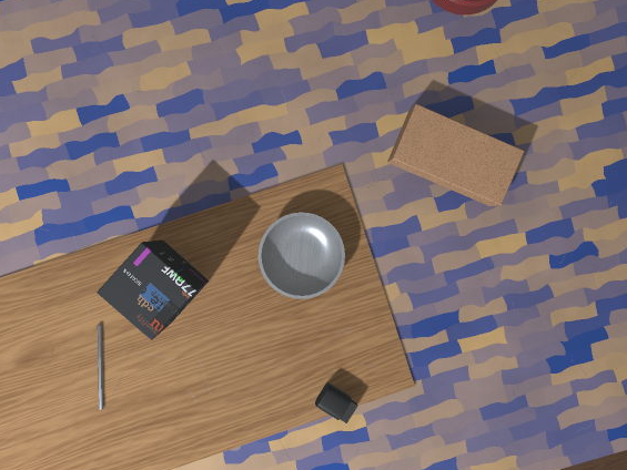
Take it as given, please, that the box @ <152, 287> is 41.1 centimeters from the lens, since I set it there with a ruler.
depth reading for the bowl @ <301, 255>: 48.8 centimeters
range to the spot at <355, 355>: 49.7 centimeters
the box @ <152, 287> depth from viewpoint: 41.1 centimeters
